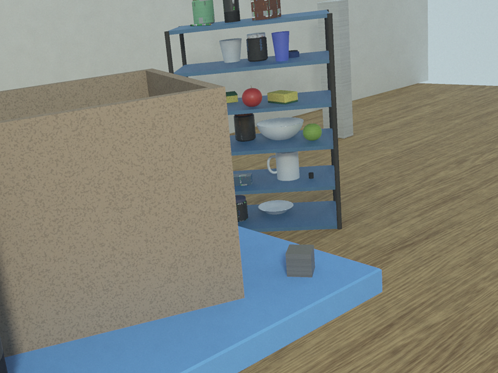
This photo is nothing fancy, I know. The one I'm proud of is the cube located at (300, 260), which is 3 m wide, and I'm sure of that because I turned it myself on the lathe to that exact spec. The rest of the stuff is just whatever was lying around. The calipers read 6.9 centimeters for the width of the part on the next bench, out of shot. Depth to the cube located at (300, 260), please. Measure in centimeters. Approximately 70.3 centimeters.
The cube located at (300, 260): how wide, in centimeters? It looks closer to 3 centimeters, so I'd double-check that 3 m.
